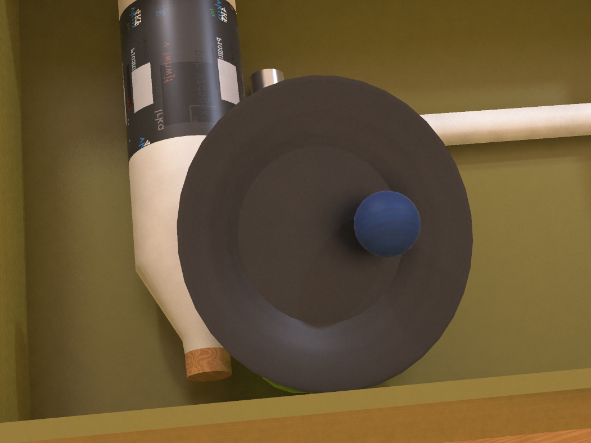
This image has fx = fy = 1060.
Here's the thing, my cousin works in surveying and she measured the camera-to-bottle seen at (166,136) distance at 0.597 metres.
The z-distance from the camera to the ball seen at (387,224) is 0.549 metres.
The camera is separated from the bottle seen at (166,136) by 0.597 metres.
